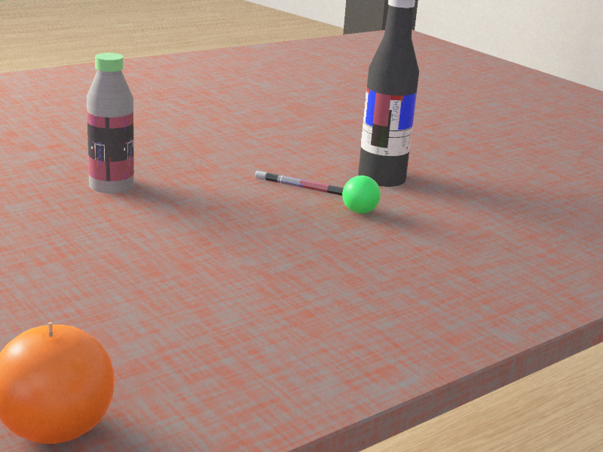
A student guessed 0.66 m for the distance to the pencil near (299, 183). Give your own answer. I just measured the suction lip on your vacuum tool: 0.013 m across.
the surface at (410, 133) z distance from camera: 1.115 m.
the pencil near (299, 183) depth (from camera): 1.101 m.
